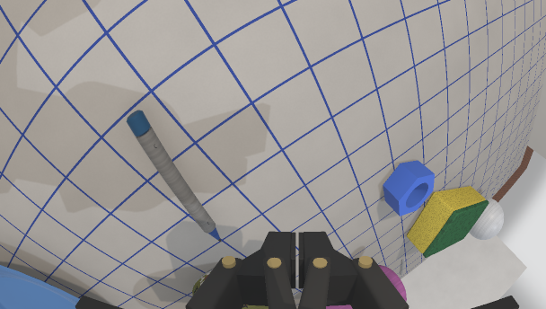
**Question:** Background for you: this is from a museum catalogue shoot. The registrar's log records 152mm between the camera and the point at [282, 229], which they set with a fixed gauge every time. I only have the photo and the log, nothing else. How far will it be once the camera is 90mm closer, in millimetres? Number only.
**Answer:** 62

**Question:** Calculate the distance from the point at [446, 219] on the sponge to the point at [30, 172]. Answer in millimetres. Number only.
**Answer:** 294

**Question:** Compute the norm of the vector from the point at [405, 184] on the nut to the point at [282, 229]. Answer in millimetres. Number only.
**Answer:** 86

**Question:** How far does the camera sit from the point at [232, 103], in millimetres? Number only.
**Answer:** 101

